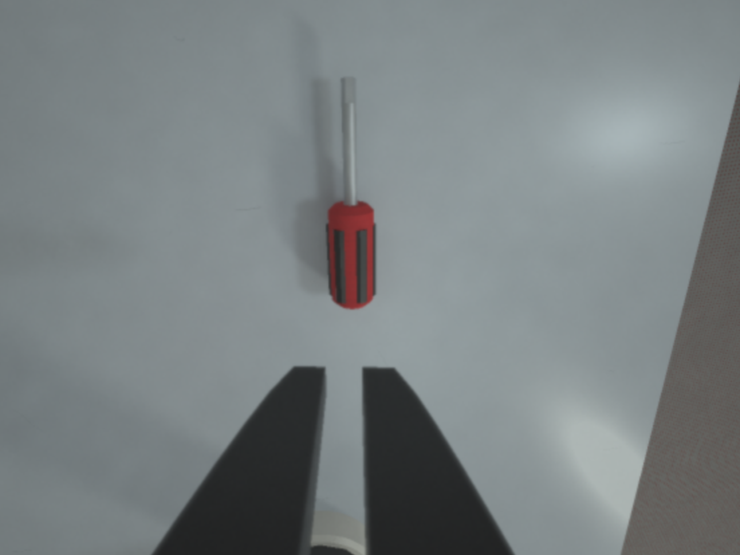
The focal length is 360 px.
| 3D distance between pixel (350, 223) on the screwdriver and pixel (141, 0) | 0.124 m |
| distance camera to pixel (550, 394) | 0.254 m |
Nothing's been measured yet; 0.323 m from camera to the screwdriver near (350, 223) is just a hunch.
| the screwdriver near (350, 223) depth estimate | 0.162 m |
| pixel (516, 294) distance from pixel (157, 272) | 0.202 m |
